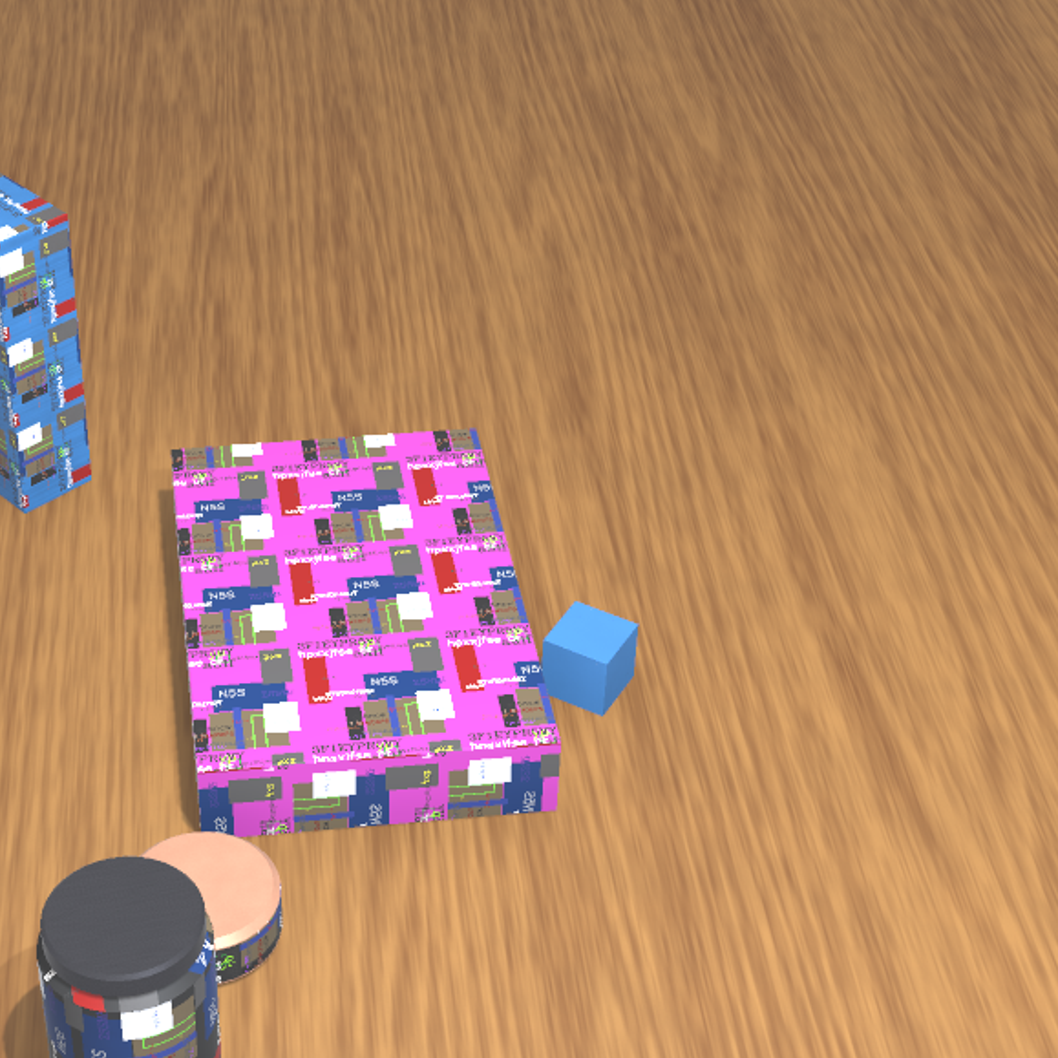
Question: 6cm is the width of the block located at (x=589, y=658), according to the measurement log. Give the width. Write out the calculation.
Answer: Real size = 6.0 cm (from the question)
There's nothing to calculate: the width is 6.0 cm.
